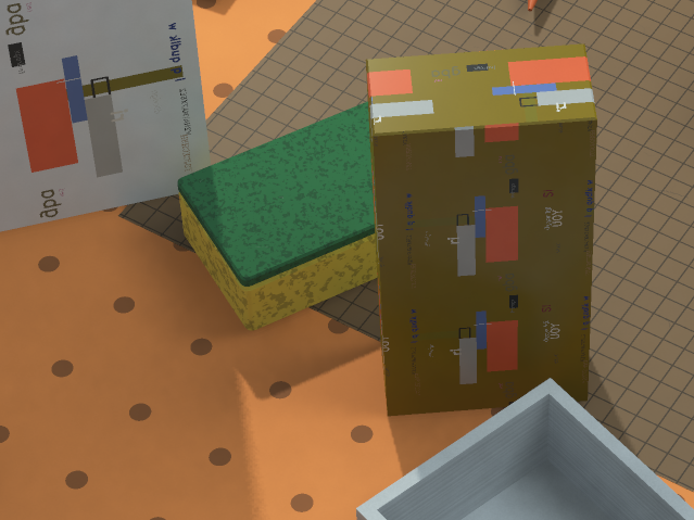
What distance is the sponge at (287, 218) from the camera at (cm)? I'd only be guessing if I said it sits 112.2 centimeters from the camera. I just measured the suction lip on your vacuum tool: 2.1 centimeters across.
124.6
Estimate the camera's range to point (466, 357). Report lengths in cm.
119.3
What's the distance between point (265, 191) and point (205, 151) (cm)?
4.7
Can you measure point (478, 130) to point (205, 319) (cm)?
21.7
